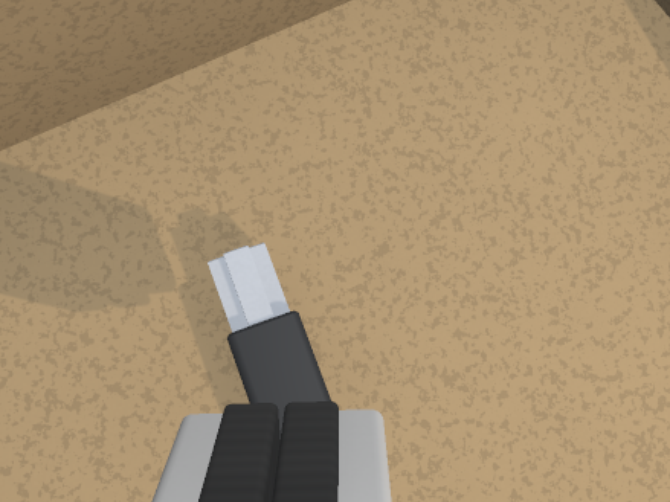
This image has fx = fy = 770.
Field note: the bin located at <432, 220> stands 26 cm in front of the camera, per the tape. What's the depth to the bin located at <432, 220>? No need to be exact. 26 cm
